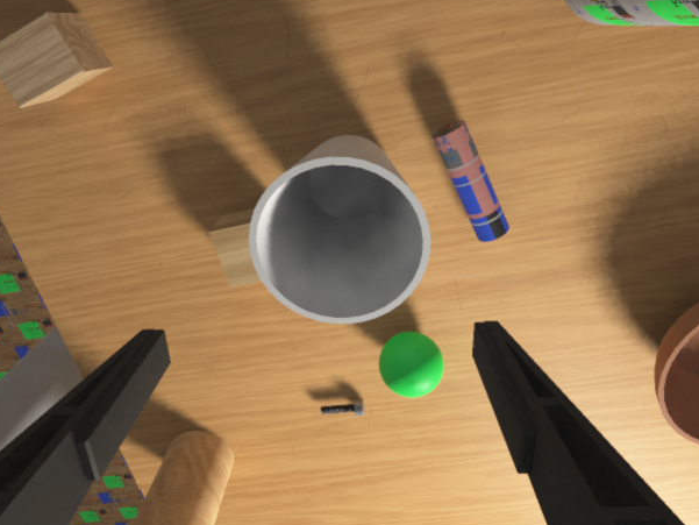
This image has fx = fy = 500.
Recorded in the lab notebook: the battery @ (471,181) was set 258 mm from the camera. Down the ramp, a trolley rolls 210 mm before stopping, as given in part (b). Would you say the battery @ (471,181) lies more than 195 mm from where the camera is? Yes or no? yes
